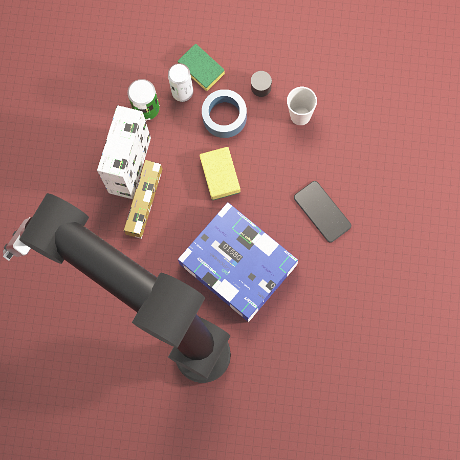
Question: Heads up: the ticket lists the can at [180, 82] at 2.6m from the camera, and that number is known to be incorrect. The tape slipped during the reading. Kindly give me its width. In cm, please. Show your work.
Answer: Depth ≈ 273.7 cm
Endpoints: (169, 84), (190, 80)
Size in pixels = √((190 - 169)² + (84 - 80)²) = 21 px
Focal length ≈ 1150 px
Real size = depth × size in pixels / focal length = 273.7 × 21 / 1150 = 5.0 cm
